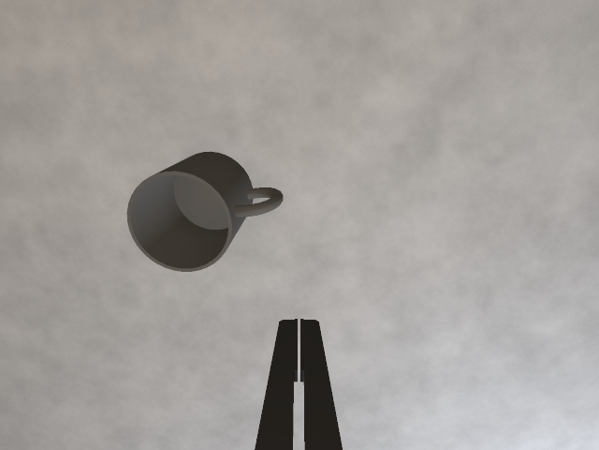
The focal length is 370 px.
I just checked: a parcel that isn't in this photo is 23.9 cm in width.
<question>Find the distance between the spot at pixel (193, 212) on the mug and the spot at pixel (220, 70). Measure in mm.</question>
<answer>around 142mm</answer>
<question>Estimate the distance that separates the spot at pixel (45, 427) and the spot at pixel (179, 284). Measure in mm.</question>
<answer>around 313mm</answer>
